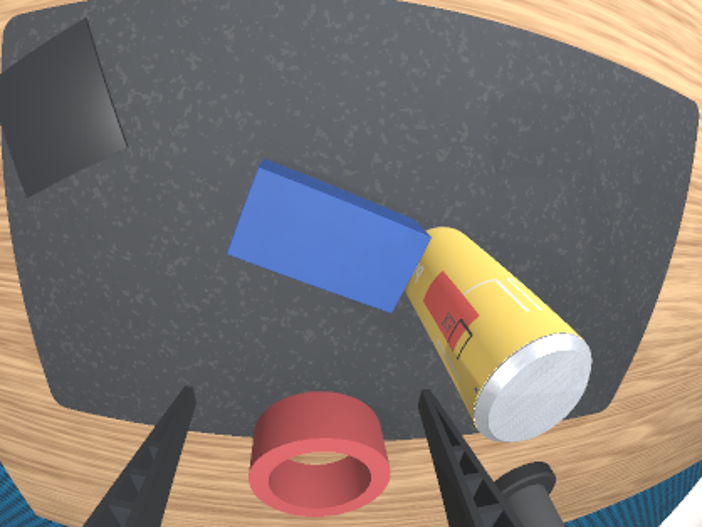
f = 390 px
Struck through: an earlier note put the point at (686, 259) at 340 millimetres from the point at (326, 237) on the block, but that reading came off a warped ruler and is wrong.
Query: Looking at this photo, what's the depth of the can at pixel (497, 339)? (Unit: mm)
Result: About 134 millimetres.
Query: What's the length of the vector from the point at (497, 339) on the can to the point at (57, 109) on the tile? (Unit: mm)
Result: About 267 millimetres.
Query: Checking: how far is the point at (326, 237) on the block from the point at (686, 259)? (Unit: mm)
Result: About 364 millimetres.
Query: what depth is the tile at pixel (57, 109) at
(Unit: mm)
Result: About 179 millimetres.
